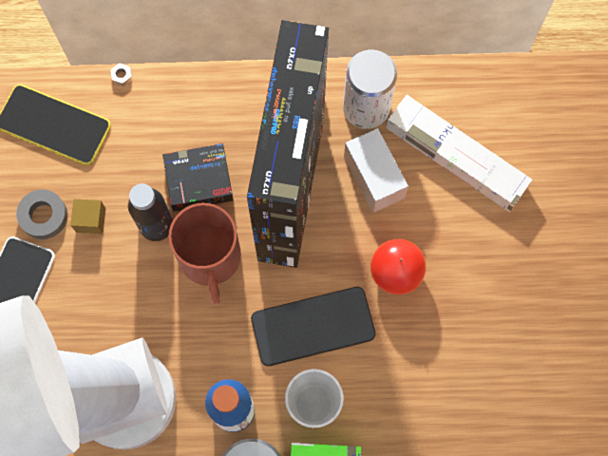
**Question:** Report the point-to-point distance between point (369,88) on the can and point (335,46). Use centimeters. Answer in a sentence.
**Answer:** In the real scene, point (369,88) on the can and point (335,46) are separated by 79.7 cm, point to point.

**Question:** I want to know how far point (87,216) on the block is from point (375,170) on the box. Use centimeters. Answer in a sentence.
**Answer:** The distance from point (87,216) on the block to point (375,170) on the box is 38.5 cm.

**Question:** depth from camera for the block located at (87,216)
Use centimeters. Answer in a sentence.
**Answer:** The range from the camera to the block located at (87,216) is 136.4 cm.

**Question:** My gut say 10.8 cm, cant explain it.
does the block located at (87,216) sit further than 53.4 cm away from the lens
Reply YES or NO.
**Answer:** YES.

